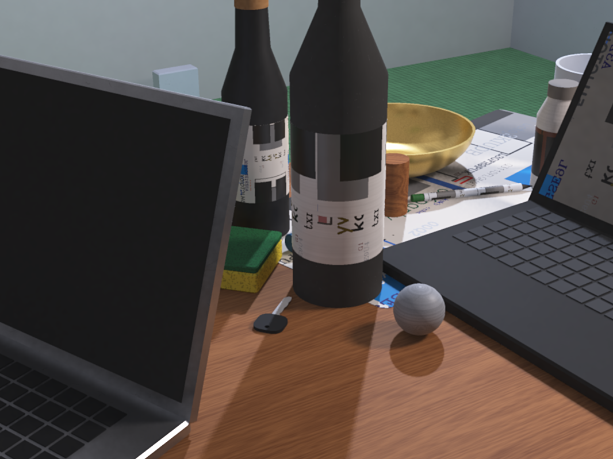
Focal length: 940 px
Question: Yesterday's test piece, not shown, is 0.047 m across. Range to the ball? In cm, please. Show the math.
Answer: Physical span ≈ 3.8 cm
Opposite edges: (393, 309), (444, 309)
Apparent span = 444 - 393 = 51 px
Distance = focal length × physical span / apparent span = 940 × 3.8 / 51 = 70.0 cm
